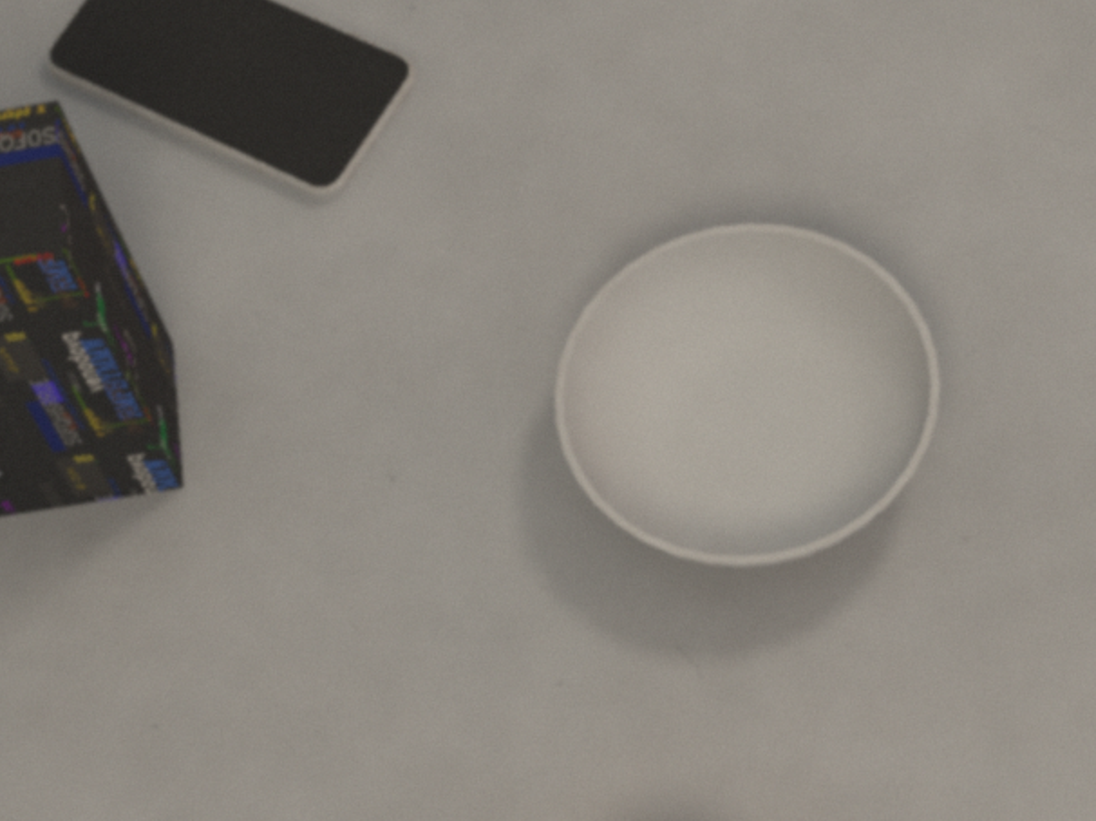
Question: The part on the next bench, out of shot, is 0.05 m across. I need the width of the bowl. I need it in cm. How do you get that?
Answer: Depth ≈ 119.2 cm
Edge pixels: (618, 523), (878, 264)
Size in the image = √((878 - 618)² + (523 - 264)²) = 367 px
Focal length ≈ 3310 px
Physical size = depth · size in the image / focal length = 119.2 · 367 / 3310 = 13.2 cm
